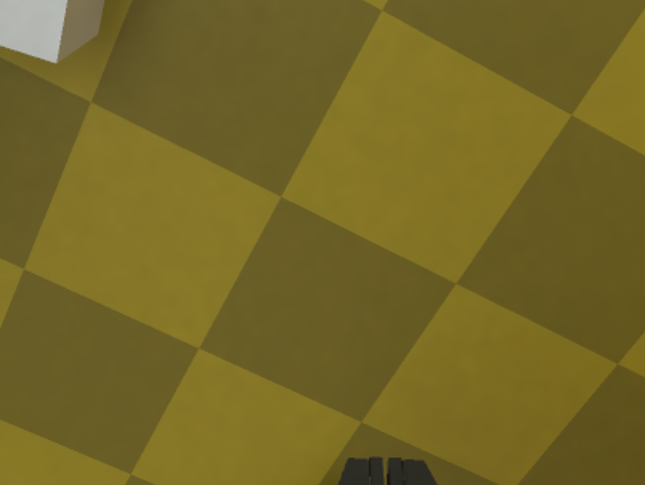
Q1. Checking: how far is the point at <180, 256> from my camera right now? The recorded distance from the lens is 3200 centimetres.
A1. That 3200 centimetres doesn't fit this picture. I'd estimate 21.8 centimetres.

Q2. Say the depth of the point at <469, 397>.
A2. 23.4 centimetres

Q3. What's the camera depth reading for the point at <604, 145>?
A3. 20.1 centimetres

